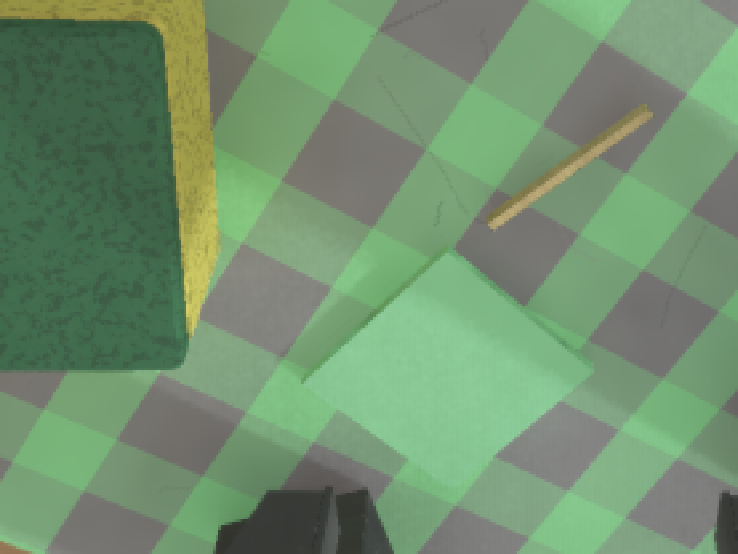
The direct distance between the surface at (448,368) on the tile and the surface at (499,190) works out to 4.3 cm.
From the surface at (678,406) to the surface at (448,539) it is 6.5 cm.
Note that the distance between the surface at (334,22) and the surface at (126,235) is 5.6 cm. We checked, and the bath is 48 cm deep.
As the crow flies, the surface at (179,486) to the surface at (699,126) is 14.3 cm.
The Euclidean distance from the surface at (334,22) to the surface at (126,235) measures 5.6 cm.
